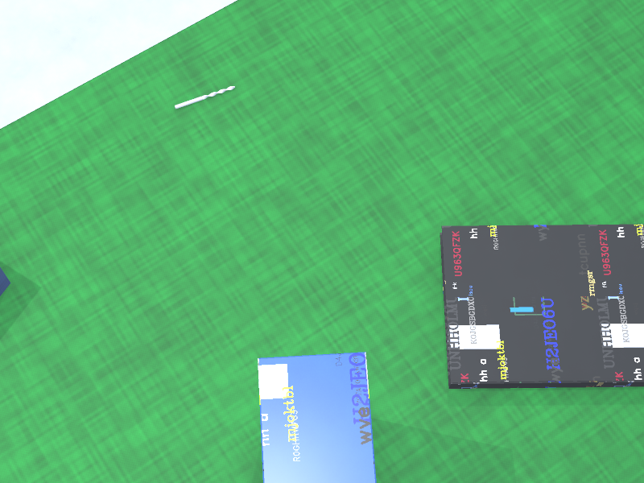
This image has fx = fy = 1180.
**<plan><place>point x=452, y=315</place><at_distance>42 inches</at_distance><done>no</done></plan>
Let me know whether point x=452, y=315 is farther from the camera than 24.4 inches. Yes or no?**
Yes

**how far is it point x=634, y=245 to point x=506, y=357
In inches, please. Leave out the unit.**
5.6

